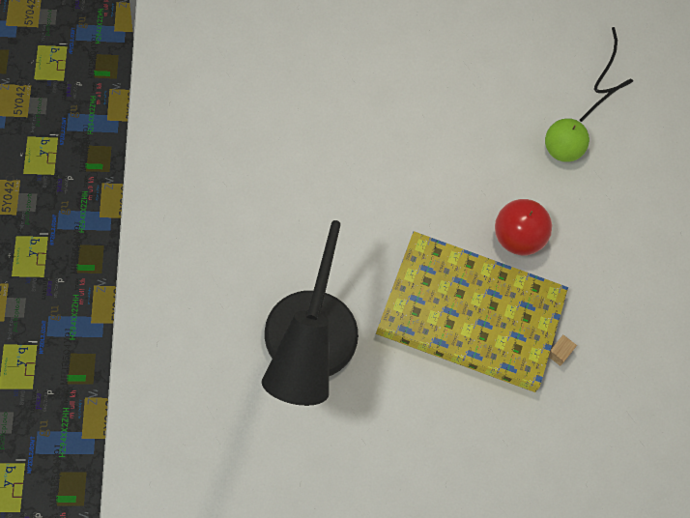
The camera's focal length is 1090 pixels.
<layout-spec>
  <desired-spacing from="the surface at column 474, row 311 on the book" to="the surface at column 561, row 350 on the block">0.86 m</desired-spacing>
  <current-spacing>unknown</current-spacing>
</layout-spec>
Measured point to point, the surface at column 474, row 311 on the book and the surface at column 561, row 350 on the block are 0.14 m apart.
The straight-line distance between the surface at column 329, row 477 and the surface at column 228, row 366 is 0.21 m.
